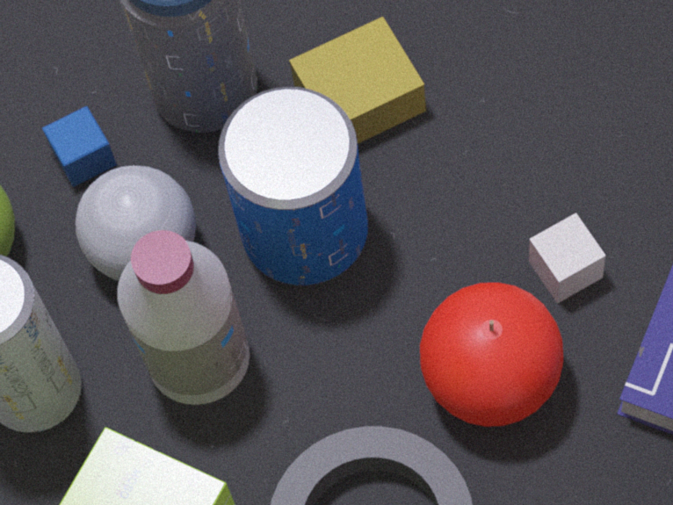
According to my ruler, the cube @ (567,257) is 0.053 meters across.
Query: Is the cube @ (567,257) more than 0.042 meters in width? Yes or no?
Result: yes
